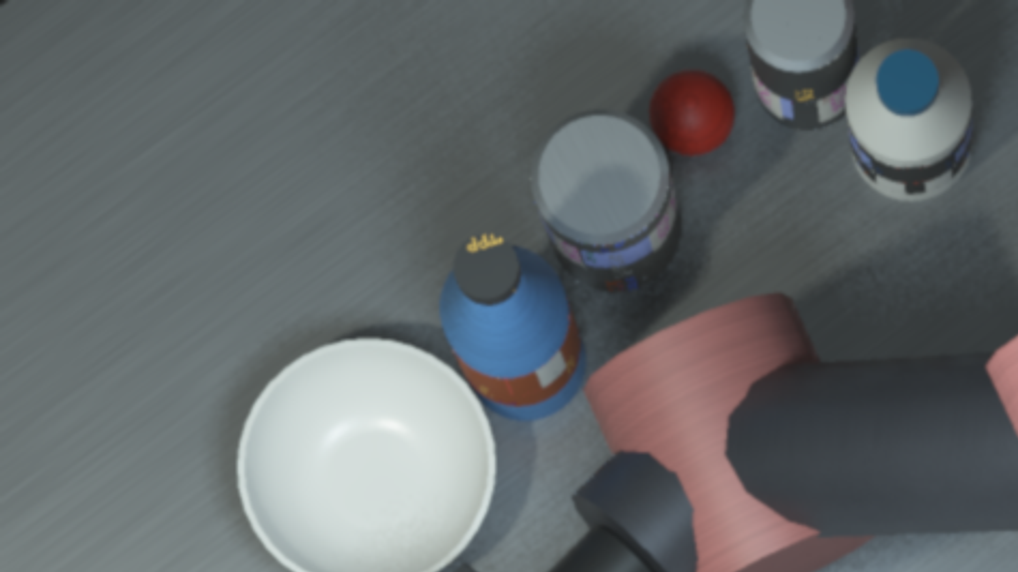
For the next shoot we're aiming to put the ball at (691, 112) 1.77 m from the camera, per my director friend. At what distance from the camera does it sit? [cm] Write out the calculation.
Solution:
Real span ≈ 4.1 cm
Opposite edges: (650, 112), (734, 112)
Span in the image = 734 - 650 = 84 px
Focal length ≈ 6120 px
Depth = focal length × real span / span in the image = 6120 × 4.1 / 84 = 298.7 cm
